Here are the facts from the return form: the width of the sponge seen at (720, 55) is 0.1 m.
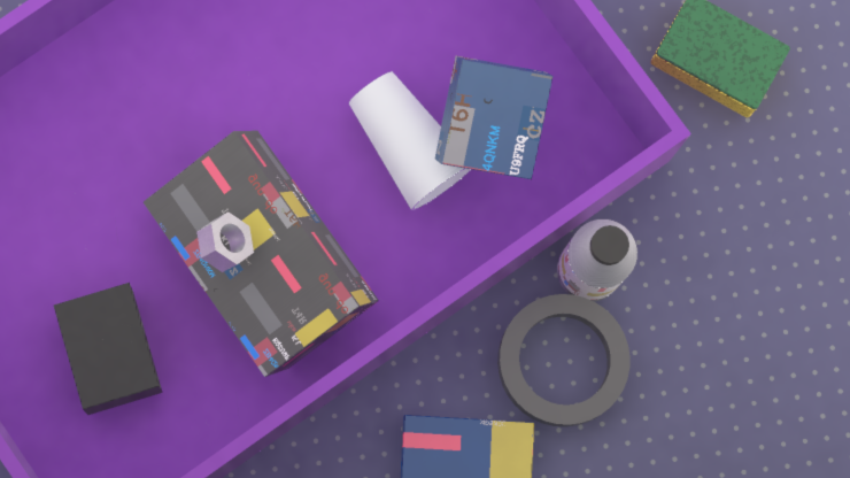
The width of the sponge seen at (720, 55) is 0.1 m.
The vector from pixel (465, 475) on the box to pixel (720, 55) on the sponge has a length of 0.43 m.
